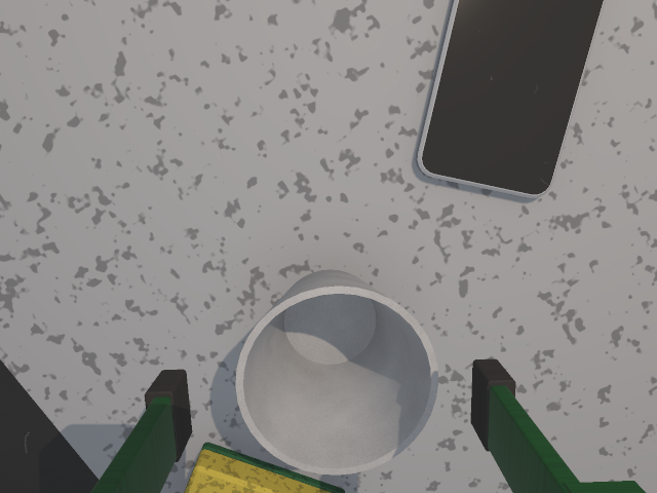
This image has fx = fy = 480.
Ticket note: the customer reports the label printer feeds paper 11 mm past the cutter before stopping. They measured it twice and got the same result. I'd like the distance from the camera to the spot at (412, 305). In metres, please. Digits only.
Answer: 0.266
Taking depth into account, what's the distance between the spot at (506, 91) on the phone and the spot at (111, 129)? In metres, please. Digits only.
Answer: 0.201
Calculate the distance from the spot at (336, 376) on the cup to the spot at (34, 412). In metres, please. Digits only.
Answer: 0.173
